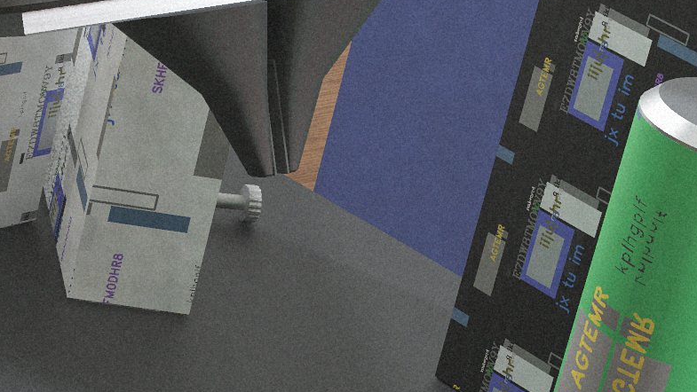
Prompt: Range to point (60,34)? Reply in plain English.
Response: 975 millimetres.

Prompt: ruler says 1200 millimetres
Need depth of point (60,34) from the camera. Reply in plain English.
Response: Using the given value, 1200 millimetres.

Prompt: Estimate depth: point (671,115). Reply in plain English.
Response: It's 1018 millimetres away.

